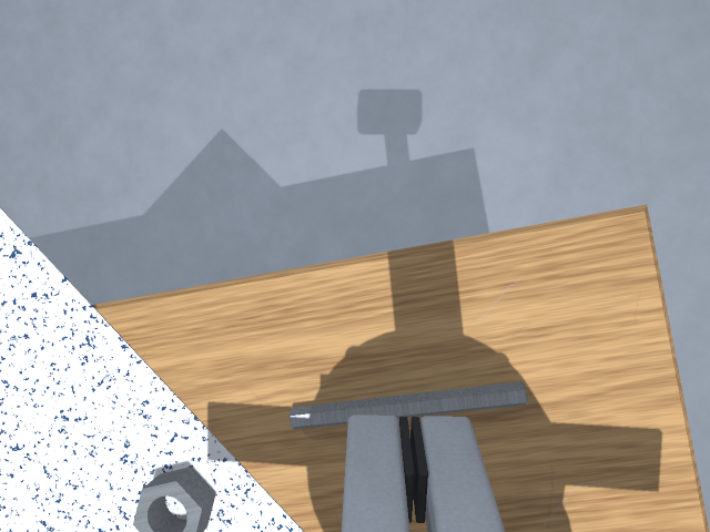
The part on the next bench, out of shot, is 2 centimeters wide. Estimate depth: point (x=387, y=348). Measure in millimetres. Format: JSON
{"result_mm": 138}
